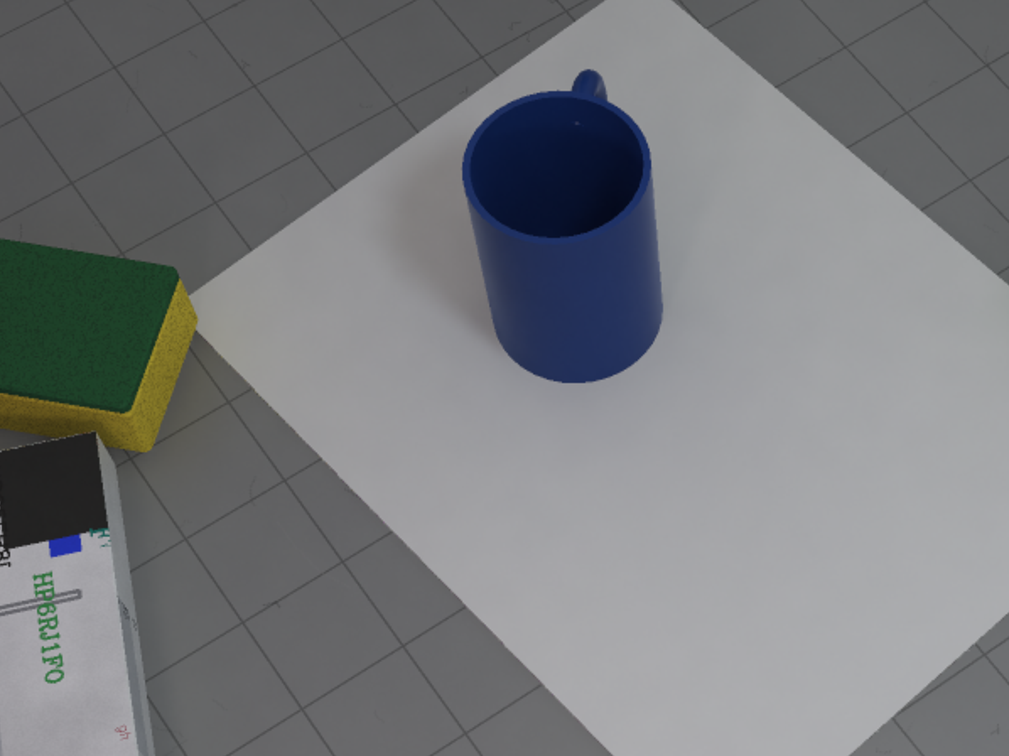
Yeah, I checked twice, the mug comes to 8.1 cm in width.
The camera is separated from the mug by 102.1 cm.
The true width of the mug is 8.1 cm.
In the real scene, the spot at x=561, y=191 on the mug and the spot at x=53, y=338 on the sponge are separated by 25 cm, point to point.
